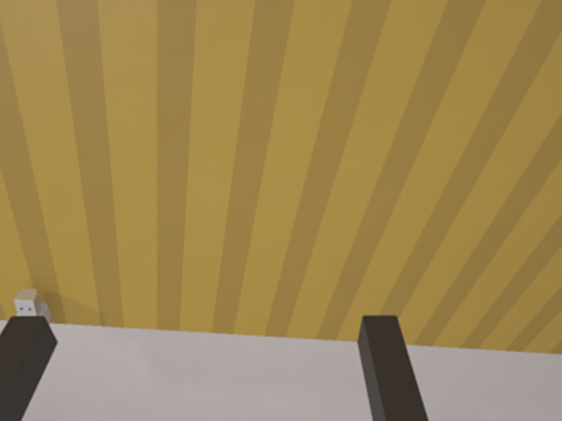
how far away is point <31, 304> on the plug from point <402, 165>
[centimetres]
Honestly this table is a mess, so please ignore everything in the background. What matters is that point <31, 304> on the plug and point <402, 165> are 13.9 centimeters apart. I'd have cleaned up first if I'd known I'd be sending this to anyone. 13.9 centimeters.
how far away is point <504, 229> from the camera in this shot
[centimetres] 15.2 centimeters.
